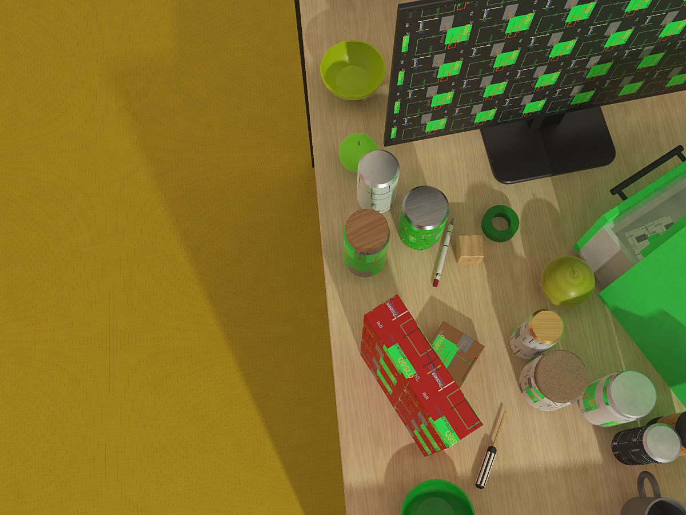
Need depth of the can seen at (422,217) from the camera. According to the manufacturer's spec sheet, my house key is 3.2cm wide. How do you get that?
Real span ≈ 7.1 cm
Opposite edges: (400, 210), (444, 225)
Span in pixels = √((444 - 400)² + (225 - 210)²) = 46 px
Focal length ≈ 730 px
Distance from the camera = focal length · real span / span in pixels = 730 · 7.1 / 46 = 112.7 cm
